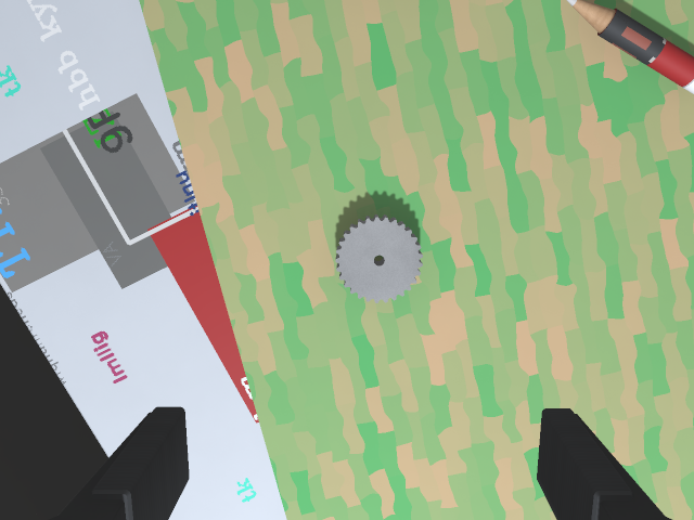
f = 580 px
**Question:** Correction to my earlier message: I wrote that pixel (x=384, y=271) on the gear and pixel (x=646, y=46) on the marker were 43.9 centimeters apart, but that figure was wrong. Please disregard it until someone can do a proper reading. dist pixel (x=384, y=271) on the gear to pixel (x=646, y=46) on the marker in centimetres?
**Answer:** 19.8 cm

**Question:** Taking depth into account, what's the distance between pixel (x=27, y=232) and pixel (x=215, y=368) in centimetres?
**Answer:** 14.2 cm

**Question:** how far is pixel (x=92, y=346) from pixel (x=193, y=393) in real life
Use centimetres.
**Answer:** 7.1 cm

